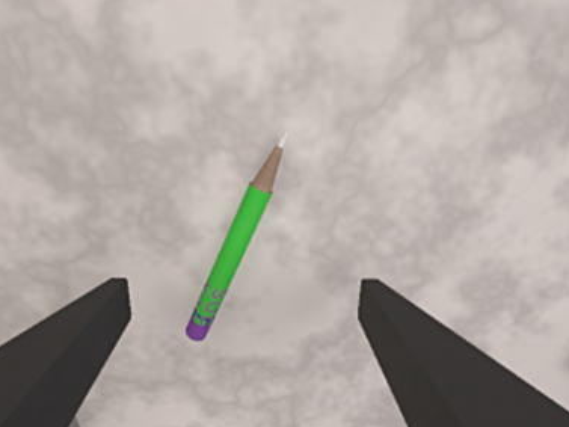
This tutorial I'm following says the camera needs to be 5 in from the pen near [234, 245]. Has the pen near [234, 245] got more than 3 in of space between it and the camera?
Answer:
Yes
